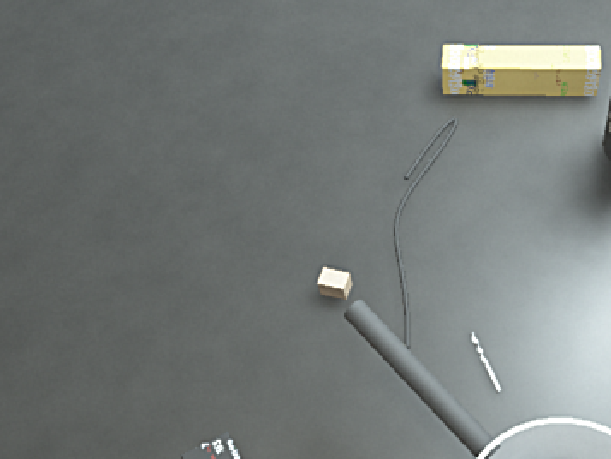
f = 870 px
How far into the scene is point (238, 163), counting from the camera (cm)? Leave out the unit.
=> 105.5
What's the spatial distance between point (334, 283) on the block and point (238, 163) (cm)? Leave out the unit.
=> 22.8
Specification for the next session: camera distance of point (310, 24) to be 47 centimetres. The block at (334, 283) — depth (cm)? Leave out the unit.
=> 90.8
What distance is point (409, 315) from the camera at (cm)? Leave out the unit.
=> 89.3
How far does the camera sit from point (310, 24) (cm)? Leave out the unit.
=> 118.4
